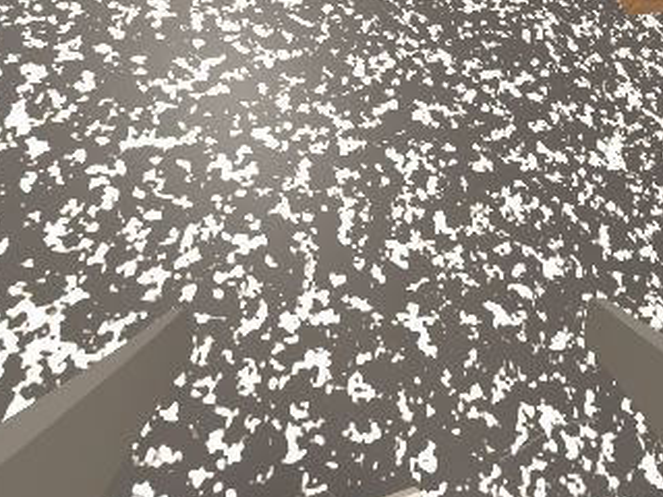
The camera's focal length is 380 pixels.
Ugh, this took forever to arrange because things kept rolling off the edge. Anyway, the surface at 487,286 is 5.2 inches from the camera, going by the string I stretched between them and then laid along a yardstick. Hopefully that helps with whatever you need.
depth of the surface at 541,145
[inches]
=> 6
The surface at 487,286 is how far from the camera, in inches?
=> 5.2
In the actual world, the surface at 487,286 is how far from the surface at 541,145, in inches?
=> 2.8
